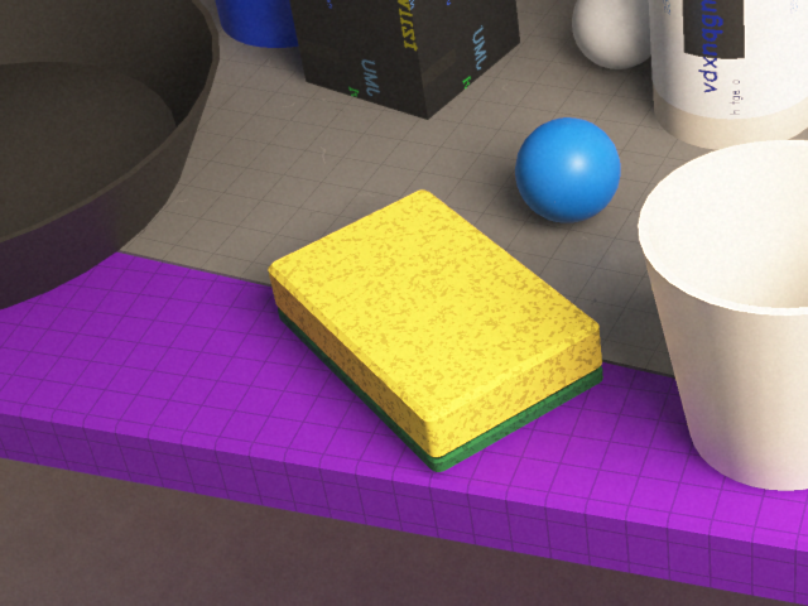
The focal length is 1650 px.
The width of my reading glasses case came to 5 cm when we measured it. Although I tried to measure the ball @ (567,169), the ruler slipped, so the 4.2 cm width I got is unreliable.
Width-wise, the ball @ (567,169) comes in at 3.9 cm.
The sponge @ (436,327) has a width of 7.3 cm.
